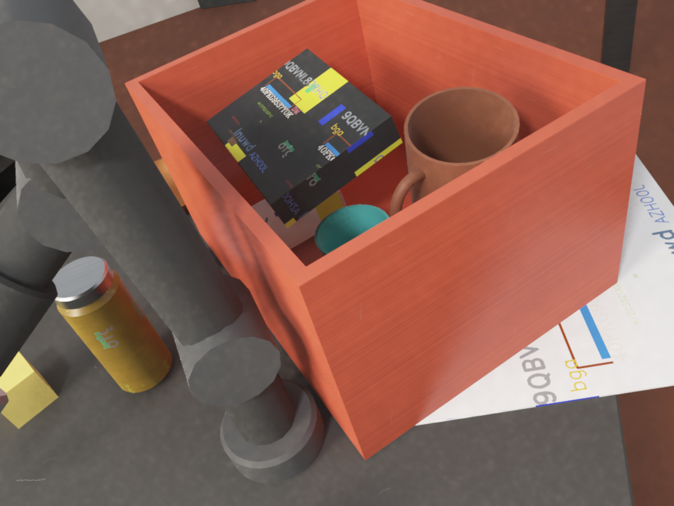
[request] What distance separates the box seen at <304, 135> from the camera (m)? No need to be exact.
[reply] Depth: 0.59 m.
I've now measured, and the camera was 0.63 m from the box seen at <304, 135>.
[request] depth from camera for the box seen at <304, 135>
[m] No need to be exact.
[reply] 0.63 m from the camera.
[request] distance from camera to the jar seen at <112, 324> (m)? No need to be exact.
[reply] 0.6 m from the camera.
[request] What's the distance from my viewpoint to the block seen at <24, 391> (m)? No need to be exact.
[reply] The depth is 0.66 m.
